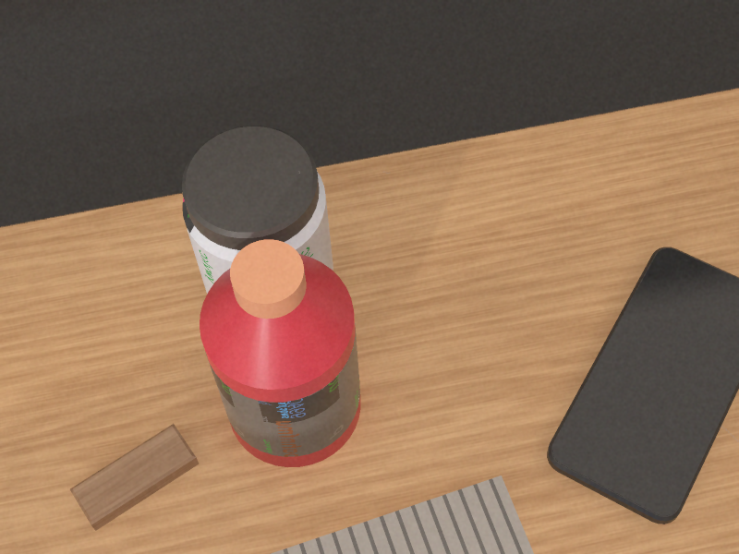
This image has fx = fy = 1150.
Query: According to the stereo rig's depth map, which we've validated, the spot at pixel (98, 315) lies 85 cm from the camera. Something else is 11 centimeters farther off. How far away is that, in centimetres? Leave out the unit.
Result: 96
